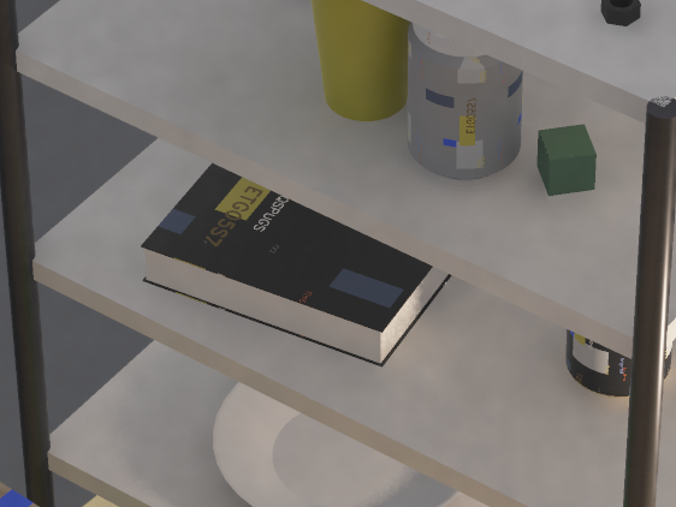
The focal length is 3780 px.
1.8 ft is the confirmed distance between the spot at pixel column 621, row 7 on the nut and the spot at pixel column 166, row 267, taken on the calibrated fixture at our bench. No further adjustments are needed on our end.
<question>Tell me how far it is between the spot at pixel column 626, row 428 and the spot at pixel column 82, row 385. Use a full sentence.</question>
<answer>The spot at pixel column 626, row 428 and the spot at pixel column 82, row 385 are 6.6 ft apart.</answer>
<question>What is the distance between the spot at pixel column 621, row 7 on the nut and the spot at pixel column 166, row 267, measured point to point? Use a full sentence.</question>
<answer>Measured in 3D, the distance from the spot at pixel column 621, row 7 on the nut to the spot at pixel column 166, row 267 is 1.8 ft.</answer>
